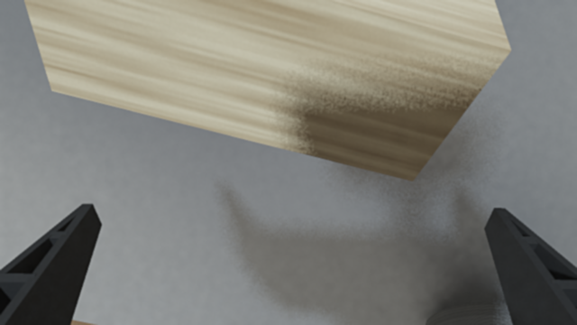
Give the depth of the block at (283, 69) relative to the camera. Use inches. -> 3.5 inches
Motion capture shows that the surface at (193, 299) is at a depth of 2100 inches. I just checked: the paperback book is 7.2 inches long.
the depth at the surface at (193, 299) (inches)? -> I think there's been a mix-up: it looks like 13.3 inches, not 2100 inches.
